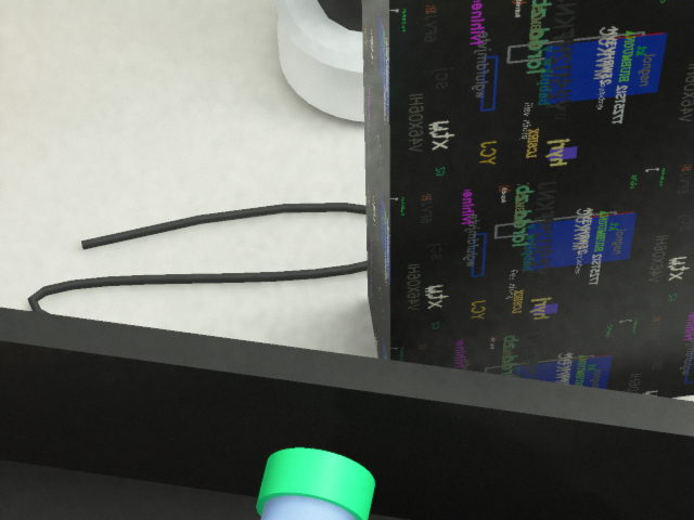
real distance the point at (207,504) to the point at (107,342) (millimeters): 77
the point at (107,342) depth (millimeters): 538
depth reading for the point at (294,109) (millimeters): 692
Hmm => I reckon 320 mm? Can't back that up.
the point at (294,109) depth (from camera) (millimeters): 692
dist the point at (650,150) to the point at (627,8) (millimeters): 58
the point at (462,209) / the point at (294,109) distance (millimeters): 189
